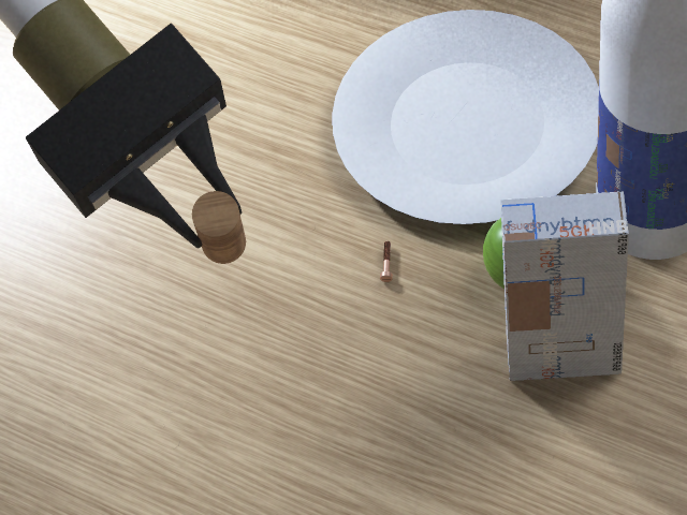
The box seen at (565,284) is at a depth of 133cm.
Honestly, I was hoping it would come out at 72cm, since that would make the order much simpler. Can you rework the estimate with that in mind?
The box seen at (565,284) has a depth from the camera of 133cm.
